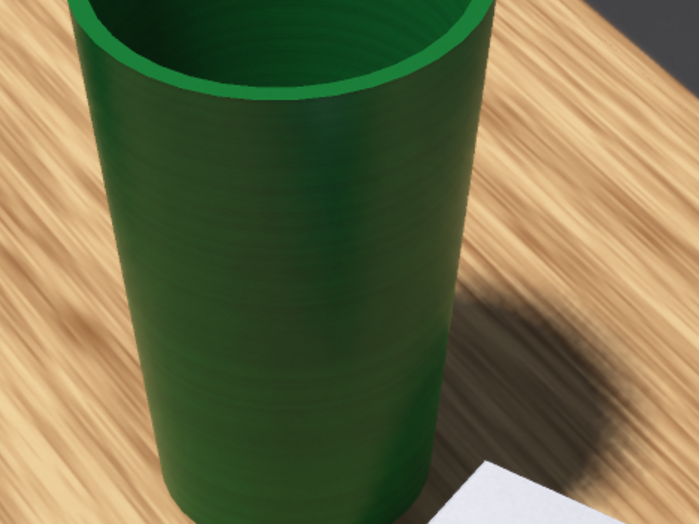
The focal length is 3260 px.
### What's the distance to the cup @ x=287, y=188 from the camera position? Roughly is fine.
~47 centimetres.

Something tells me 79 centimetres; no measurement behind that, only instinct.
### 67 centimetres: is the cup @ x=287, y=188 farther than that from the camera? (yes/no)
No.

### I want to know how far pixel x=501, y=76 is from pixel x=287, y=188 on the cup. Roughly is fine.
~16 centimetres.

